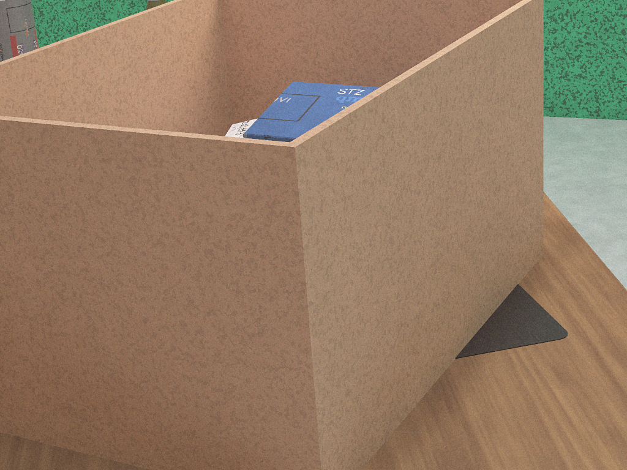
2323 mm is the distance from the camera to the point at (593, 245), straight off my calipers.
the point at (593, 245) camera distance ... 2323 mm
